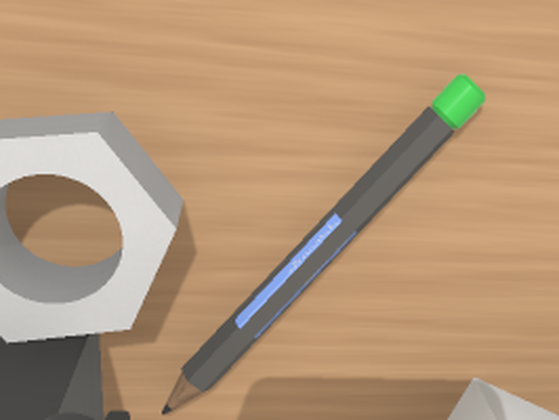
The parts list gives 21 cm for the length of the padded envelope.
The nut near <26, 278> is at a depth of 18 cm.
